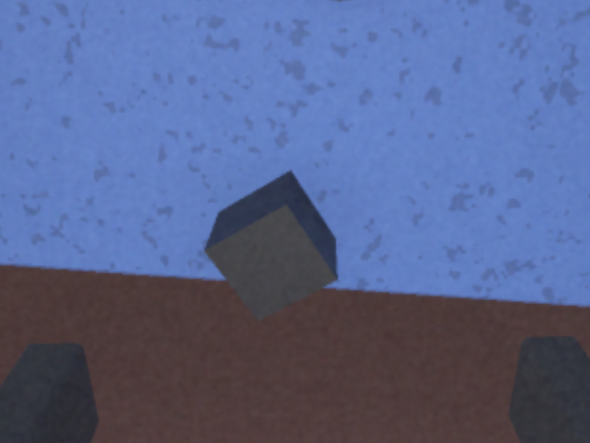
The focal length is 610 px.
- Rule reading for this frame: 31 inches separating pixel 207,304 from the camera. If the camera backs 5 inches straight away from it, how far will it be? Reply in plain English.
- That would be 36 inches.
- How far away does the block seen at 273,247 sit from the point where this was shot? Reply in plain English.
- The depth of the block seen at 273,247 is 6 inches.
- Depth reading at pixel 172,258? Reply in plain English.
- The distance from the camera to pixel 172,258 is 8 inches.
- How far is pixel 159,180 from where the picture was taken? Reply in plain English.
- The depth of pixel 159,180 is 7 inches.
